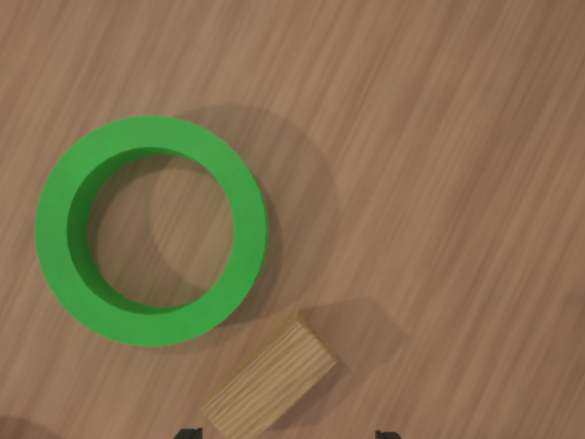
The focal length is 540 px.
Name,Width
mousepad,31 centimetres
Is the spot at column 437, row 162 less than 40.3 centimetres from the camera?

yes

